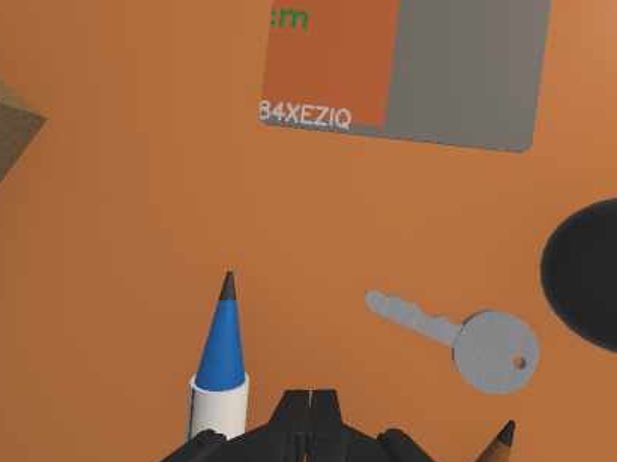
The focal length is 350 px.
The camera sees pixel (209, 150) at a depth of 11.8 cm.
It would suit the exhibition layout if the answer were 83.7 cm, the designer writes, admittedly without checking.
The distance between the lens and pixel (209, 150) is 11.8 cm.
